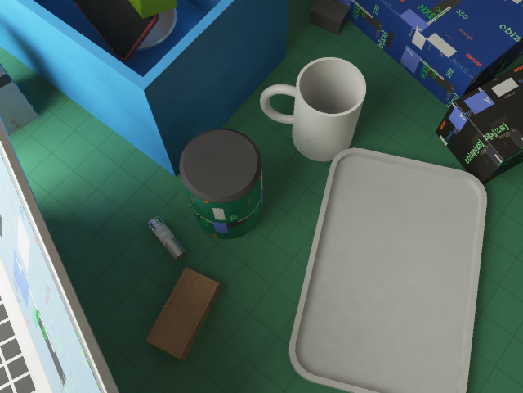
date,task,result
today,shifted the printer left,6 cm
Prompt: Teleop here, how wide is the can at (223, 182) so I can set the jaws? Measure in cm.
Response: 7

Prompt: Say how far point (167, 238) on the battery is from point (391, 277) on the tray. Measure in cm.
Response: 23.1

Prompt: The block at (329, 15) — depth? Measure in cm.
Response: 65.4

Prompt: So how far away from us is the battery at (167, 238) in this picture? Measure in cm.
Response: 55.8

